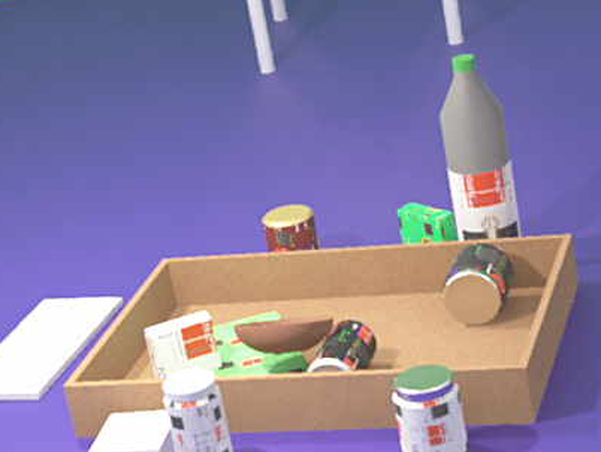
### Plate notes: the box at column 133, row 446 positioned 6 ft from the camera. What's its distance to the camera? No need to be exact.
6 ft.

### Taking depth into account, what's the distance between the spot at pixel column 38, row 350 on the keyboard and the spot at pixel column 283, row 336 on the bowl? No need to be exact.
1 ft.

